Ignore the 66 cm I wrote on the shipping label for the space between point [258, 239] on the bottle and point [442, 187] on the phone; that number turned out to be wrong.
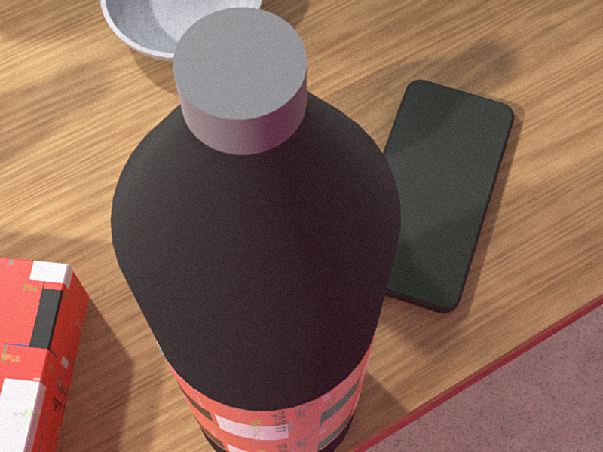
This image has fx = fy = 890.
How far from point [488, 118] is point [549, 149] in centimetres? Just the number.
4.1

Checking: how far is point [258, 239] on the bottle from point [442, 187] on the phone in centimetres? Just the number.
31.2

